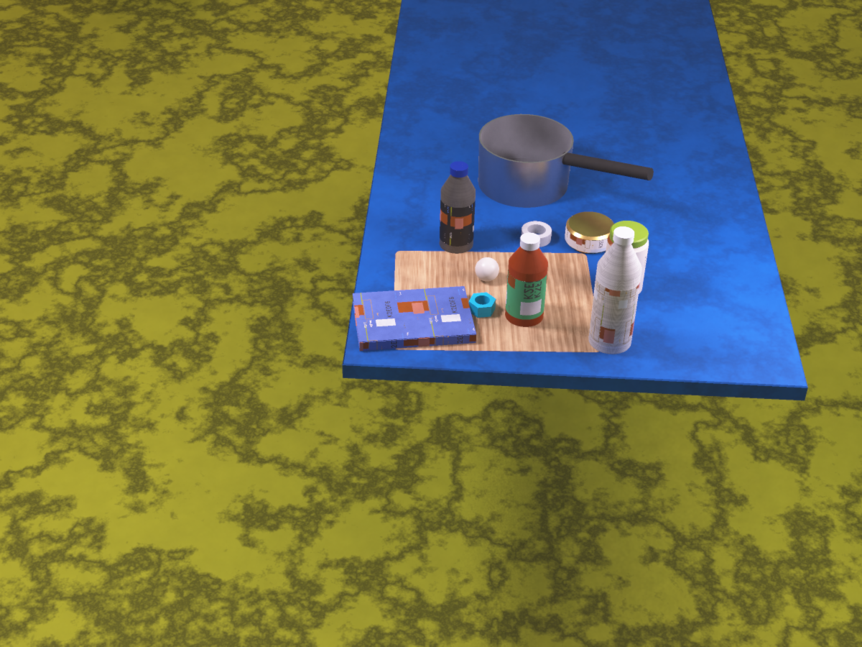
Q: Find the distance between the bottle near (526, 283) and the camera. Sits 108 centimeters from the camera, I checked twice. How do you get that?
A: Distance: about 108.0 cm (from the question)
So the depth is 108.0 cm.
